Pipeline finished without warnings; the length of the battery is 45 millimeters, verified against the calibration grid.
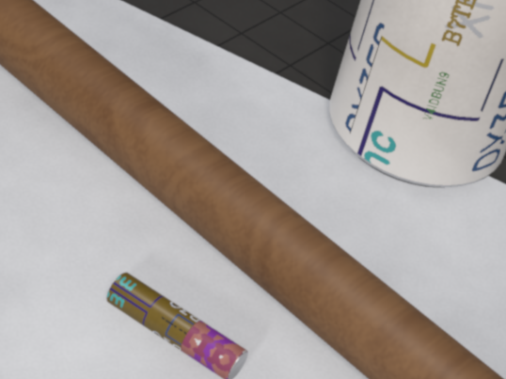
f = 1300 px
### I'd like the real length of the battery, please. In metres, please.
0.045 m

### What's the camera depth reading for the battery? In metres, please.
around 0.369 m

